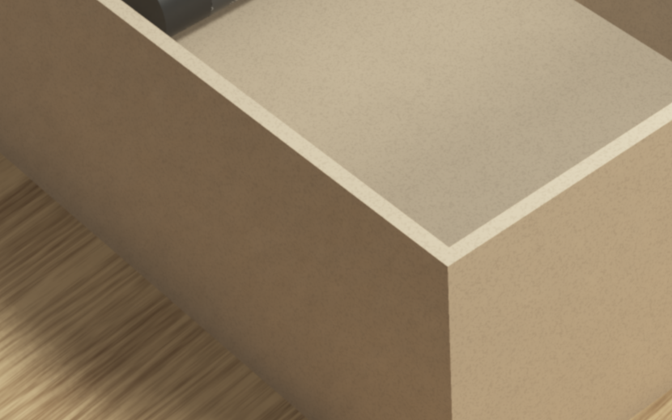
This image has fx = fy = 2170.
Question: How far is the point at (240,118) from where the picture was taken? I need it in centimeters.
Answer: 114.9

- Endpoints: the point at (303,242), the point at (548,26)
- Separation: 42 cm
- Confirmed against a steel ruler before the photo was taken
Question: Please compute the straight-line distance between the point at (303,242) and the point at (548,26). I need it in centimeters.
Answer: 42

